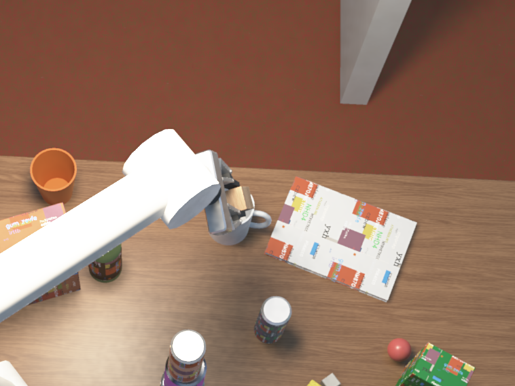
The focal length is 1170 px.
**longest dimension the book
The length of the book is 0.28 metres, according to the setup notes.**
0.28 metres

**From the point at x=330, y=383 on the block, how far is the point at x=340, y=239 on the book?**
0.33 metres

